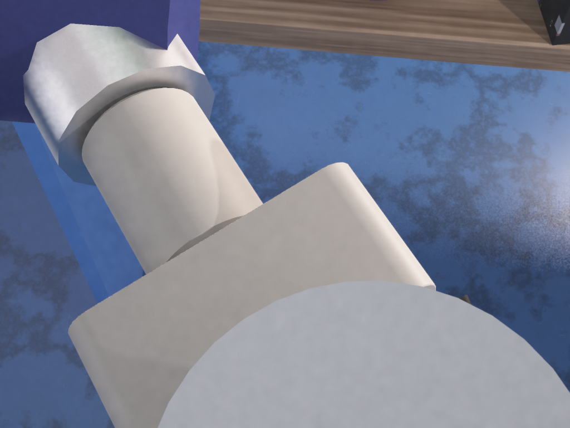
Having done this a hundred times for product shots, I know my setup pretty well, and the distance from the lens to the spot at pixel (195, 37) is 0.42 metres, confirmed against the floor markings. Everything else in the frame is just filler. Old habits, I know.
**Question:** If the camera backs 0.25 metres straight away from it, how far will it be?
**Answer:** 0.67 metres

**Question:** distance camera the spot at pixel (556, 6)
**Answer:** 0.577 metres

